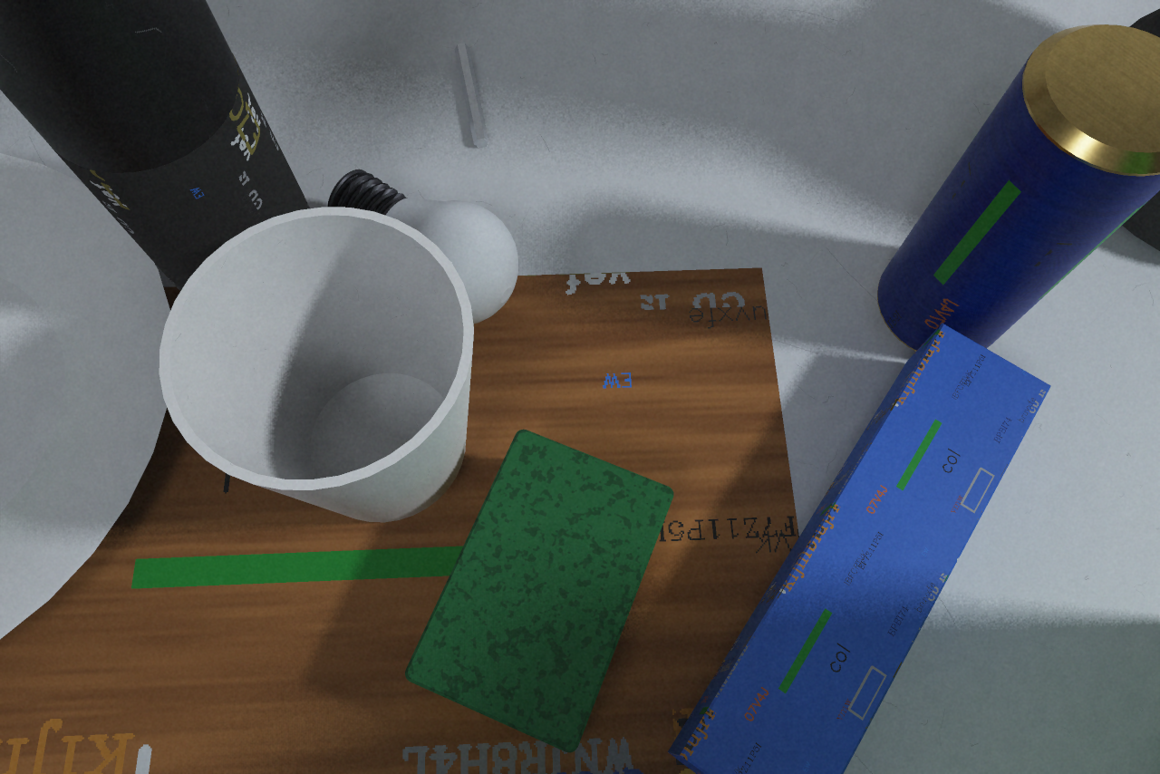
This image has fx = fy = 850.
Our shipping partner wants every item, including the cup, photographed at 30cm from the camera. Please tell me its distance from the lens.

approximately 32.3cm

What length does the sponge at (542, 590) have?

approximately 9cm

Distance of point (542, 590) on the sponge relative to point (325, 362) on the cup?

approximately 12.2cm

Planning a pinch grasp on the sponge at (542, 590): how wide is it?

approximately 5.9cm

